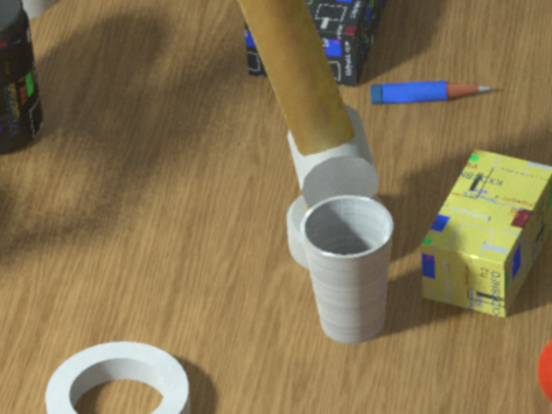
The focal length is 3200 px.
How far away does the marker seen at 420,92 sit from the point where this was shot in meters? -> Somewhere near 2.79 metres.
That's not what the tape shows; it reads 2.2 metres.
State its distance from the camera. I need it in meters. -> 2.2 metres, as you mentioned.
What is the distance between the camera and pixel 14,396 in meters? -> The depth is 2.02 metres.
